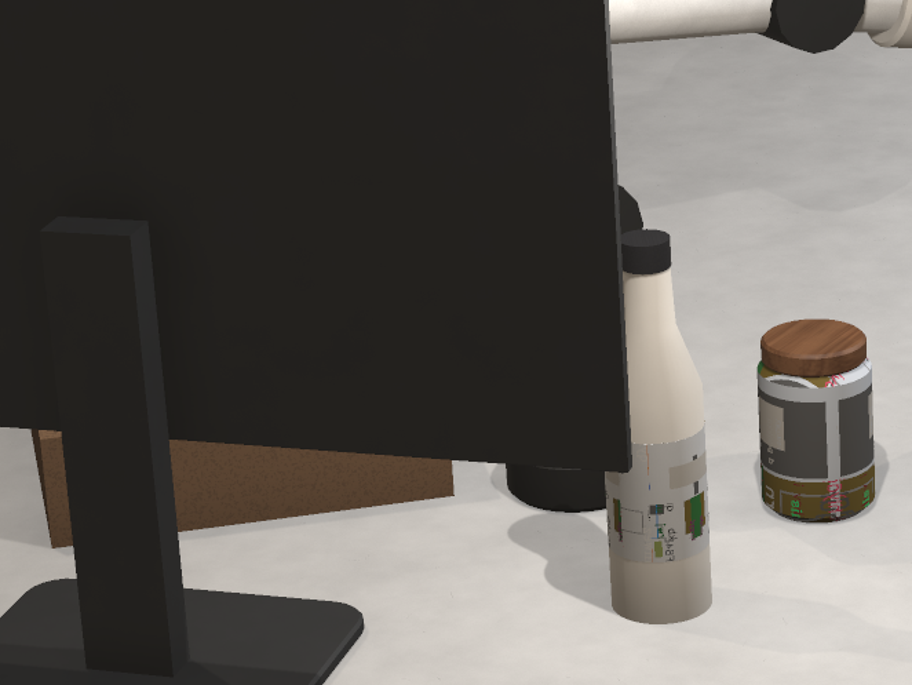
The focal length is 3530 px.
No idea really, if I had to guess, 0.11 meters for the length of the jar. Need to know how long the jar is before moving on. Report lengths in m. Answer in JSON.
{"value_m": 0.13}
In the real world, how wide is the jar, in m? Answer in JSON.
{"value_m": 0.07}
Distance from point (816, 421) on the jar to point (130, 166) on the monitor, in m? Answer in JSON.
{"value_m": 0.48}
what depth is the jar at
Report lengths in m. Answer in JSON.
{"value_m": 2.17}
